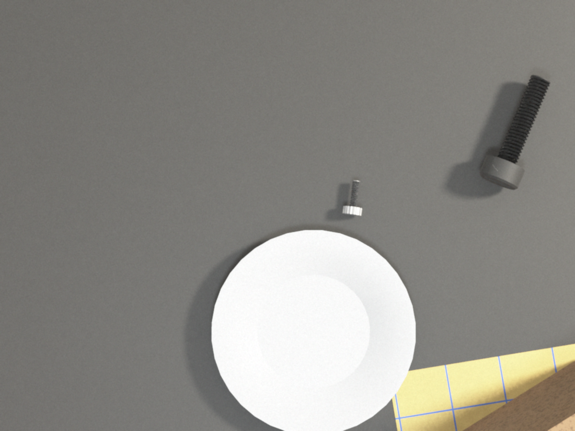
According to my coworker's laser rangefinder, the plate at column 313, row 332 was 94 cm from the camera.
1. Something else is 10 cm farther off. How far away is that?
104 cm.
